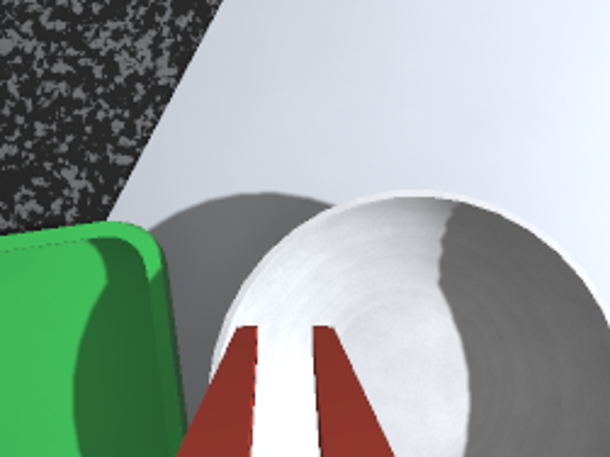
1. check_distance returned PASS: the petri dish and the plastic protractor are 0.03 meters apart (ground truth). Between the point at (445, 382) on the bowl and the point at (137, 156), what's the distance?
0.182 meters
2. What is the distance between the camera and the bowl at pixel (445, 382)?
0.363 meters
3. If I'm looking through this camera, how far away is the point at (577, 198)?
0.369 meters
